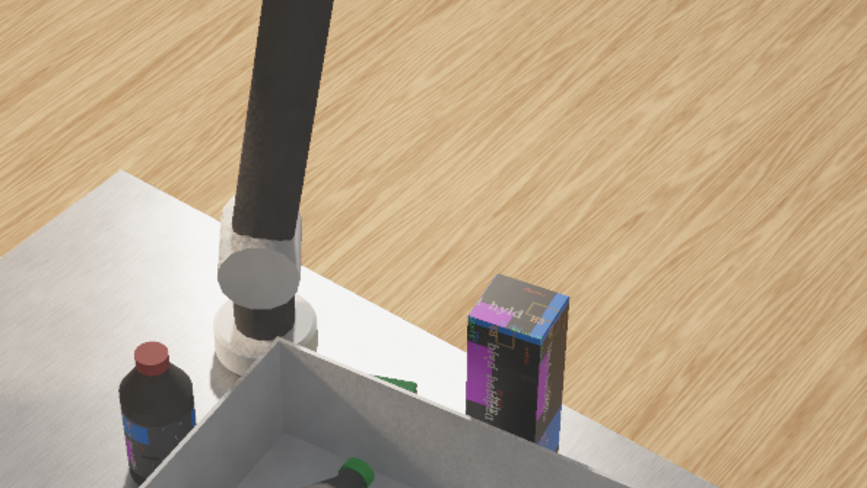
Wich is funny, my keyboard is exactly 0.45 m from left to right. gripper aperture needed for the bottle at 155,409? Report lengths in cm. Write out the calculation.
Depth ~ 189.7 cm
Endpoints: (121, 416), (195, 406)
Size in the image = sqrt((195 - 121)**2 + (416 - 406)**2) = 75 px
Focal length ~ 2160 px
True size = depth * size in the image / focal length = 189.7 * 75 / 2160 = 6.6 cm
